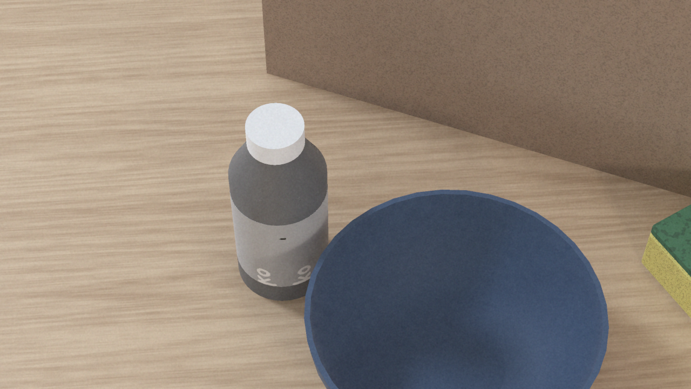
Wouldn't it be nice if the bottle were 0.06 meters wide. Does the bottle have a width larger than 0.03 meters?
yes

